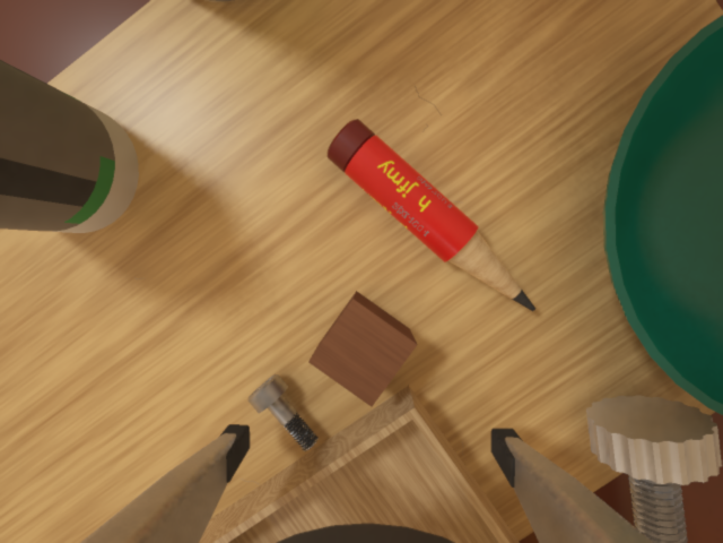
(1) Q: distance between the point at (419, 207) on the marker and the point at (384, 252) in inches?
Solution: ~1.1 inches.
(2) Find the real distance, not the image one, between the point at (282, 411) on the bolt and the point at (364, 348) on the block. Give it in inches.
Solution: ~1.8 inches.
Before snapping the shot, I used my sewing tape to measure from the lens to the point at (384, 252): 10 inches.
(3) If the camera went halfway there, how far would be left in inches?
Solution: 5 inches.
